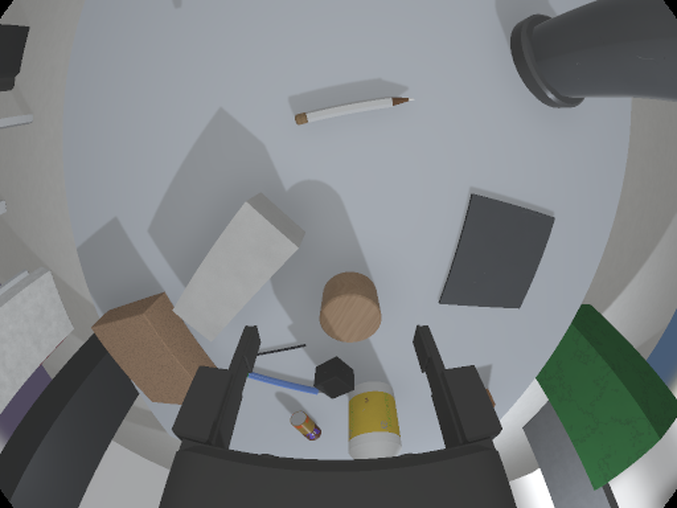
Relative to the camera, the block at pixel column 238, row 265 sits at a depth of 181 mm.
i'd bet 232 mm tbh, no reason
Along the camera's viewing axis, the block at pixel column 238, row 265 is 181 mm out.
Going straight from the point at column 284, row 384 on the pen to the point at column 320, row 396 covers 52 mm.
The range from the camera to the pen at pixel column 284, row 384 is 274 mm.
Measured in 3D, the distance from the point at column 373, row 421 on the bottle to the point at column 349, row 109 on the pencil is 284 mm.
